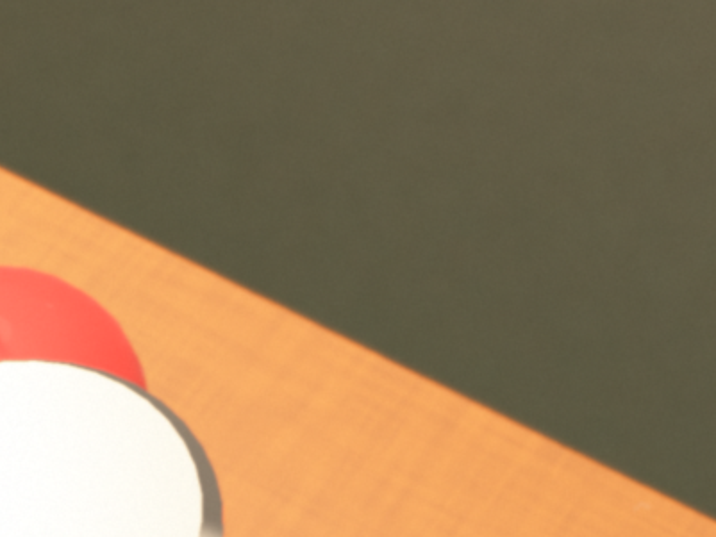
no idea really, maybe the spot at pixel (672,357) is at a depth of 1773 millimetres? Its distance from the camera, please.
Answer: 1289 millimetres.
